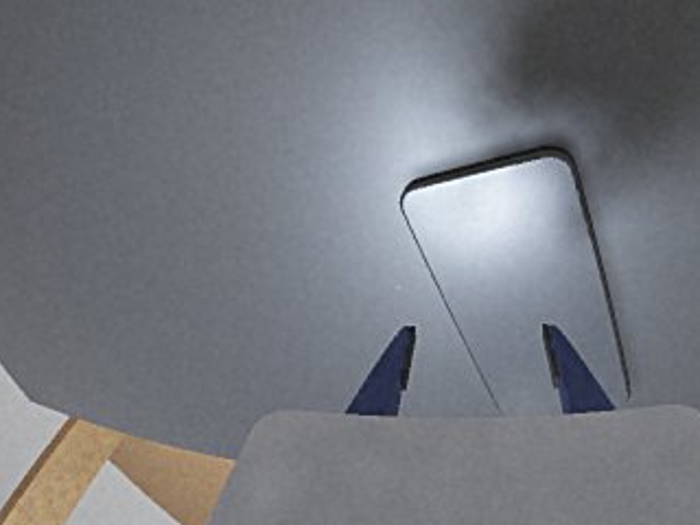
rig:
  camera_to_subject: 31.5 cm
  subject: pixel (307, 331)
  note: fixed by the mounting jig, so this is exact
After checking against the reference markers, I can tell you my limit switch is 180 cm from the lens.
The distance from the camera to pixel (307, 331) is 31.5 cm.
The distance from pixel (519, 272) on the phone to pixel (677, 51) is 12.2 cm.
